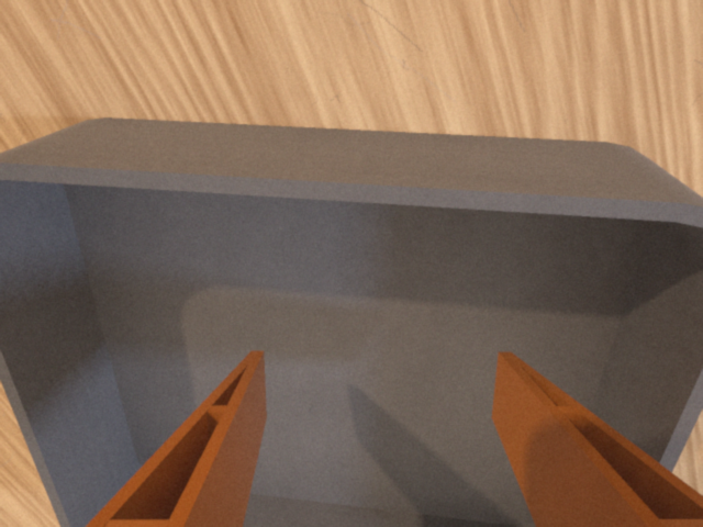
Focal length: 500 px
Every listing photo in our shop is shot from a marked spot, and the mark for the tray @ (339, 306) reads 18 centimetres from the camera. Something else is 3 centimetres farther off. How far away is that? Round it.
21 centimetres.
